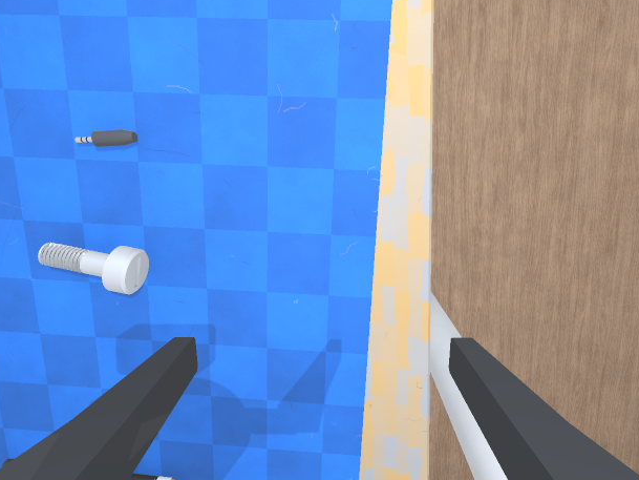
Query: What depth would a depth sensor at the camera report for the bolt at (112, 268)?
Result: 0.218 m from the camera.
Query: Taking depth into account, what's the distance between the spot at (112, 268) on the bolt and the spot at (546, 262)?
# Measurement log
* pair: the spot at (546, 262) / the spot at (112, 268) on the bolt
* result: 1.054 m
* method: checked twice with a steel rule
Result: The answer is 1.054 m.
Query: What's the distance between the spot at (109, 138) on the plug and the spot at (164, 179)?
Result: Straight line: 0.039 m.
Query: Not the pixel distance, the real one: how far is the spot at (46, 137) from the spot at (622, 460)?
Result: 1.587 m
